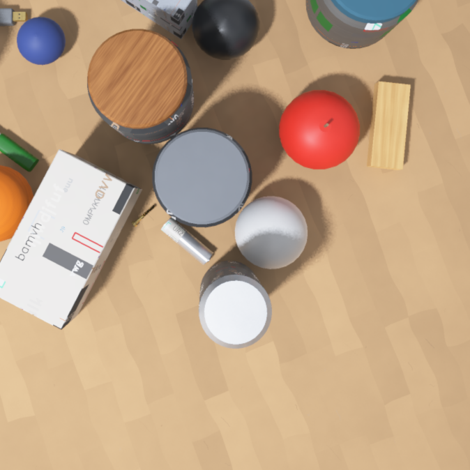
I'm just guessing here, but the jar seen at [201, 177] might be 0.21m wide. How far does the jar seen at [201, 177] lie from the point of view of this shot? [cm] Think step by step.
Physical size ≈ 7.8 cm
Edges: (152, 177), (252, 177)
Apparent size = 252 − 152 = 100 px
Focal length ≈ 730 px
Depth = focal length × physical size / apparent size = 730 × 7.8 / 100 = 56.9 cm
